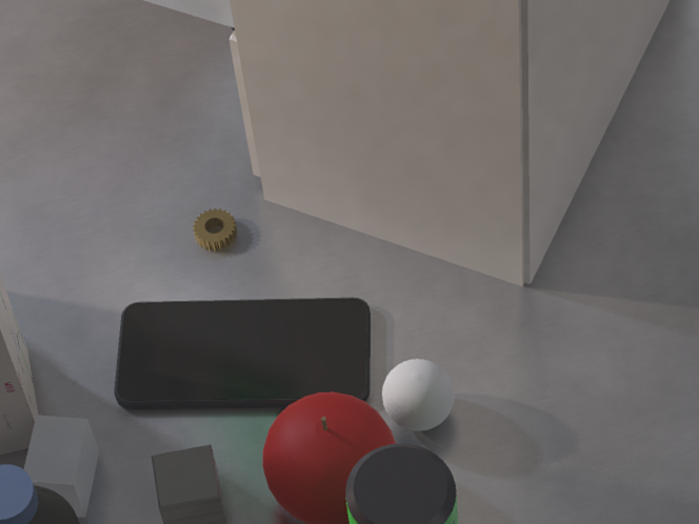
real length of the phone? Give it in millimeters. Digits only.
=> 147
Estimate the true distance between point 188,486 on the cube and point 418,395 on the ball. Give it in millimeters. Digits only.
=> 135
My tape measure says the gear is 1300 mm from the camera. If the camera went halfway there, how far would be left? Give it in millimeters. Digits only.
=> 650
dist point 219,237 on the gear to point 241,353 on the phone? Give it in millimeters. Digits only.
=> 86
